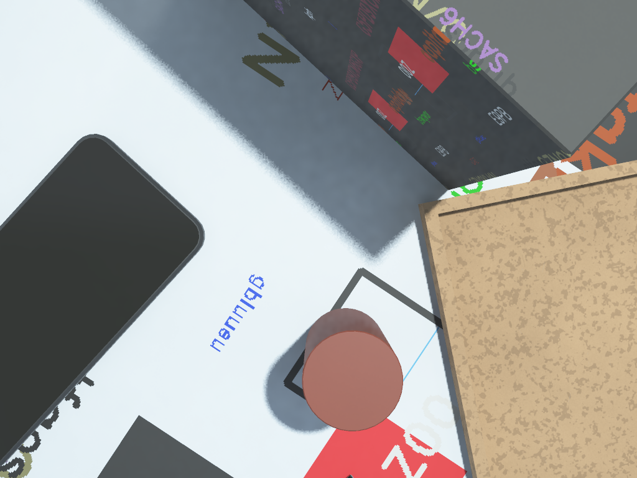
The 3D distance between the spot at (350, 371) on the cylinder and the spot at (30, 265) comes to 17.3 centimeters.
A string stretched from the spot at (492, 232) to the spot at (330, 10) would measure 16.8 centimeters.
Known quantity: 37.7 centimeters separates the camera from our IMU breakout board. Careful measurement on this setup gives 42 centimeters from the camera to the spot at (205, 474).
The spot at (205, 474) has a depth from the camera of 42 centimeters.
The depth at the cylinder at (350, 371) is 33 centimeters.
